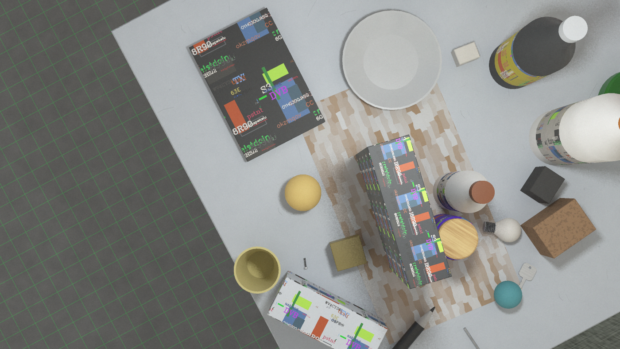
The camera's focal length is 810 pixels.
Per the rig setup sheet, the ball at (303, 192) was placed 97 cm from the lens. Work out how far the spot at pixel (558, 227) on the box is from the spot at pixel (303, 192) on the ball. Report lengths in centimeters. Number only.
30
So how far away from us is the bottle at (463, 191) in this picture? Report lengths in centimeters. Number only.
87
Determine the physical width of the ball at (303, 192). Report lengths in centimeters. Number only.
4
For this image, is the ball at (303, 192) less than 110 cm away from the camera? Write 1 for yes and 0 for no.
1
